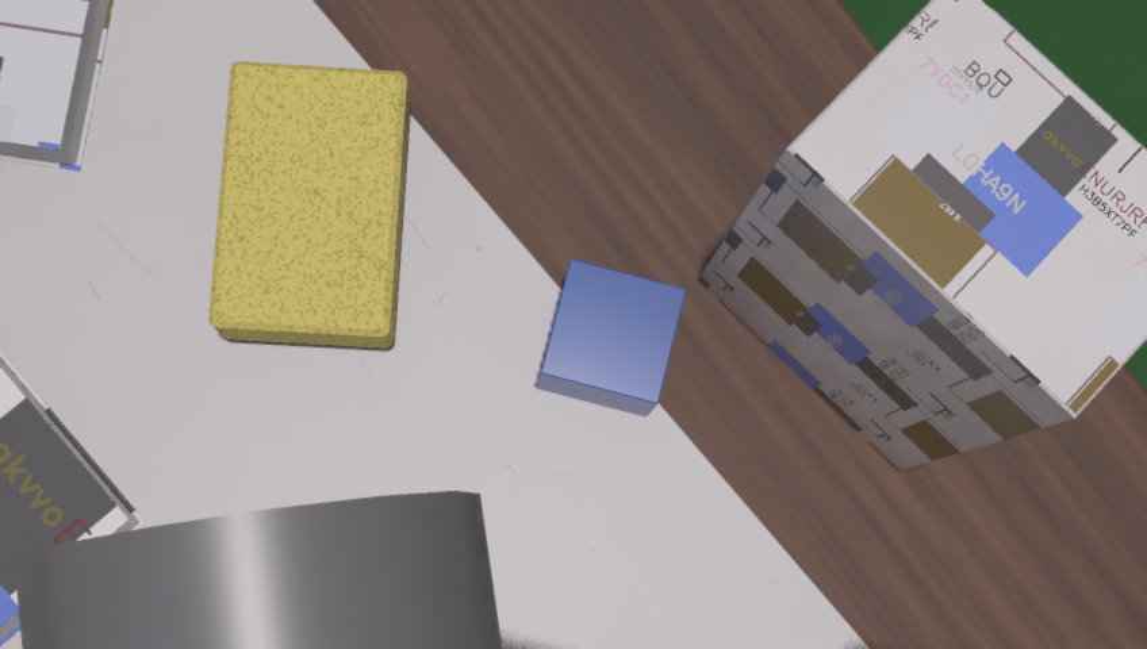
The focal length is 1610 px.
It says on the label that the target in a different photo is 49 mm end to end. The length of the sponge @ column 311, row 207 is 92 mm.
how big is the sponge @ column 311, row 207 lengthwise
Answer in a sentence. The span of the sponge @ column 311, row 207 along its longest direction is 92 mm.
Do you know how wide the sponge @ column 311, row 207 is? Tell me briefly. In reality, the sponge @ column 311, row 207 is 60 mm wide.
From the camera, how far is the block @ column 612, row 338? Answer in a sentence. The block @ column 612, row 338 has a depth from the camera of 516 mm.
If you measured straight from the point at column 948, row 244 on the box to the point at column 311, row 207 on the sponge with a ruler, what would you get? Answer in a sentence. The point at column 948, row 244 on the box and the point at column 311, row 207 on the sponge are 220 mm apart.
